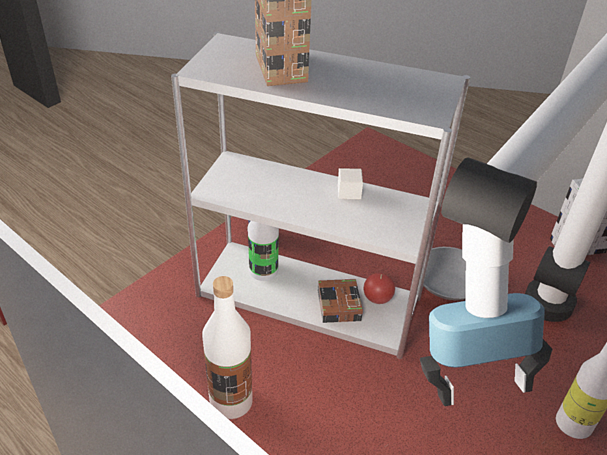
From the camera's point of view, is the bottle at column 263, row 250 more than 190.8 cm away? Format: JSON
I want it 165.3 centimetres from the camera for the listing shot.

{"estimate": false}

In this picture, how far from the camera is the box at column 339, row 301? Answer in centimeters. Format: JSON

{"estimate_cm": 129.2}

